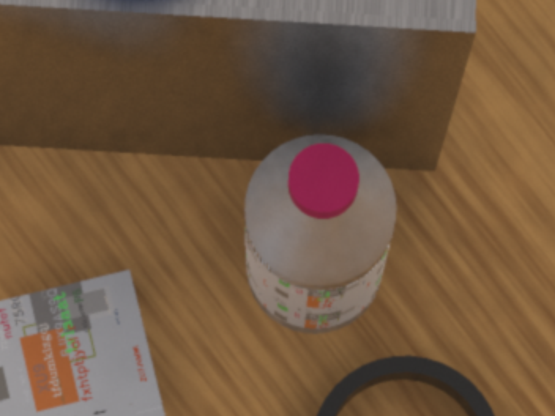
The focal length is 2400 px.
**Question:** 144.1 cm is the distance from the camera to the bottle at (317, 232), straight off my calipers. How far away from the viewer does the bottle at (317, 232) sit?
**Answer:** 144.1 cm.

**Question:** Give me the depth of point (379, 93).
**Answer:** 149.5 cm.

